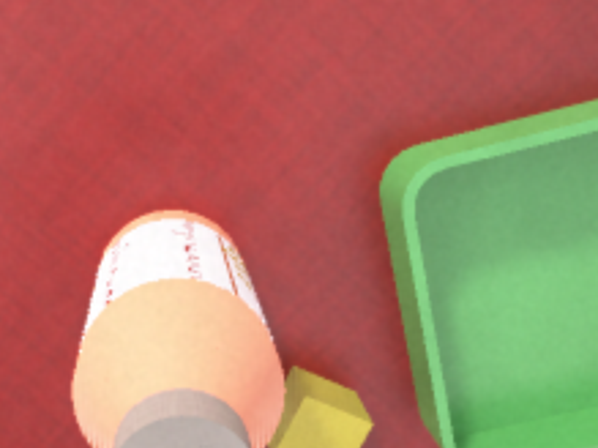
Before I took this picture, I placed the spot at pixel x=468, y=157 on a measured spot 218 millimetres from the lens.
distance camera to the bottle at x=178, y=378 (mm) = 141
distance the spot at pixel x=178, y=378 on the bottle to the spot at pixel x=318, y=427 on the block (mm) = 98
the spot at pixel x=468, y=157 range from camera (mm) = 218
